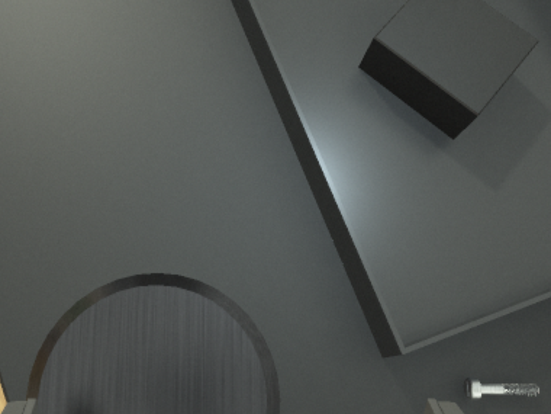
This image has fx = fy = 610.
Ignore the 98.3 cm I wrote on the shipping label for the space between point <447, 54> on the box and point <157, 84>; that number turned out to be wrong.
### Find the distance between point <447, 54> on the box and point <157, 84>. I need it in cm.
14.3

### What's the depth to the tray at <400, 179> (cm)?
31.1

